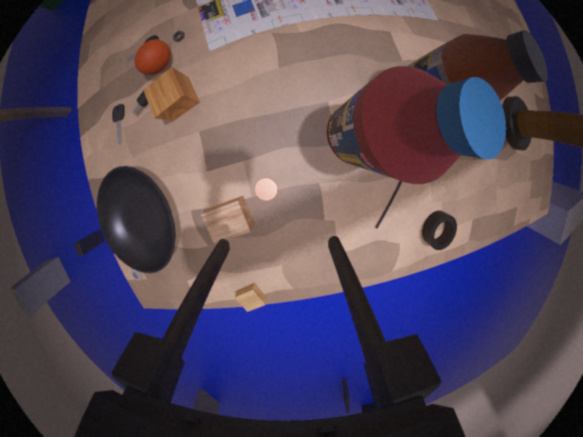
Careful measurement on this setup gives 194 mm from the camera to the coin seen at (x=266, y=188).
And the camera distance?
194 mm
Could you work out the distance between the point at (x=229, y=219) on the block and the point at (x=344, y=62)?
approximately 189 mm
